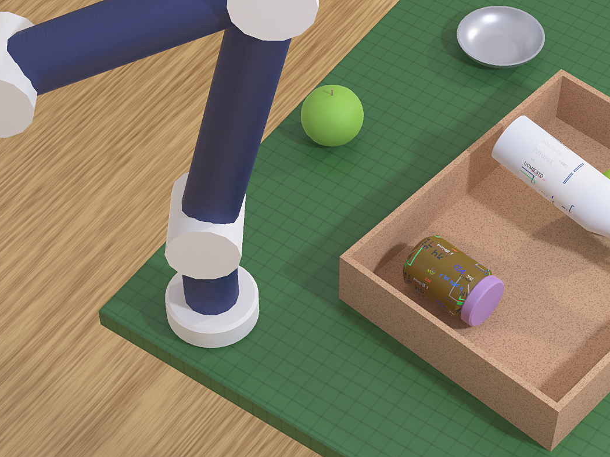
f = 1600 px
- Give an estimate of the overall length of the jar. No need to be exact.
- Roughly 0.1 meters.
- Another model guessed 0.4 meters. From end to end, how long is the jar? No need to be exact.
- Looks like 0.1 meters.
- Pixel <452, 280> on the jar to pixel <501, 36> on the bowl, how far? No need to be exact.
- Roughly 0.5 meters in a straight line.
